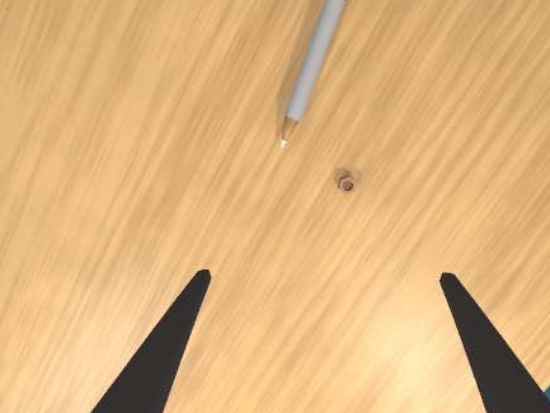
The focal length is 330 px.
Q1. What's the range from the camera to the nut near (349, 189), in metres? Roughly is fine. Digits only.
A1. 0.26

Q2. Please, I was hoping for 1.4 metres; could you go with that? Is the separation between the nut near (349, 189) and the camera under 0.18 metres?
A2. No

